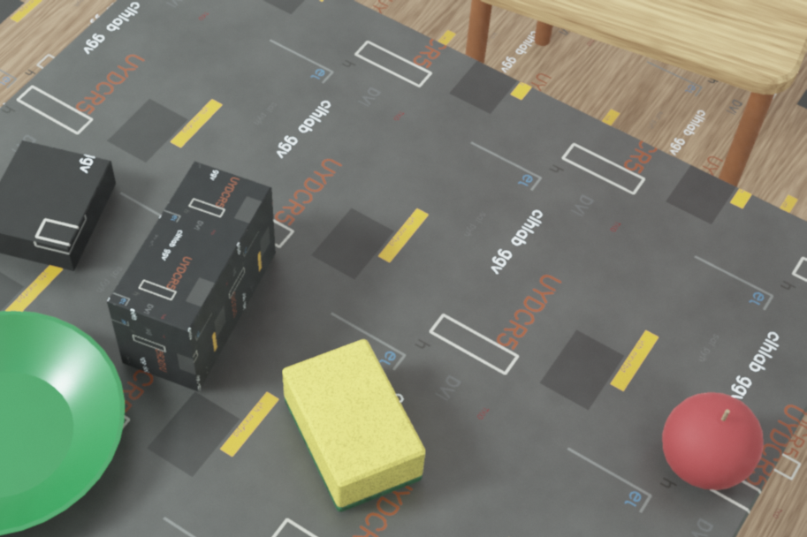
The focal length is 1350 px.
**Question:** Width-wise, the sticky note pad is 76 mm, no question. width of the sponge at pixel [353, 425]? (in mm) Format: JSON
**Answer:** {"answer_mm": 64}

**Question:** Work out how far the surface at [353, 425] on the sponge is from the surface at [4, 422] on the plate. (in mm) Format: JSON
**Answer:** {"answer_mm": 227}

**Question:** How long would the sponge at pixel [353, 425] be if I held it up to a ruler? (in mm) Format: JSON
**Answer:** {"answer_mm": 96}

